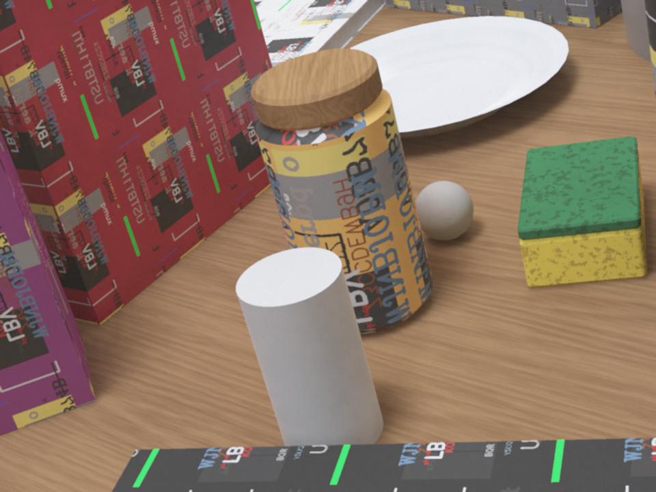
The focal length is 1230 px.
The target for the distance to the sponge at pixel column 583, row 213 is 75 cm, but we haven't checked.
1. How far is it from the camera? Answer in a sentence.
The camera is 58 cm from the sponge at pixel column 583, row 213.
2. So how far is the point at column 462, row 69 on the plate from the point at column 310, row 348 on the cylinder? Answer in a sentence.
My estimate is 40 cm.
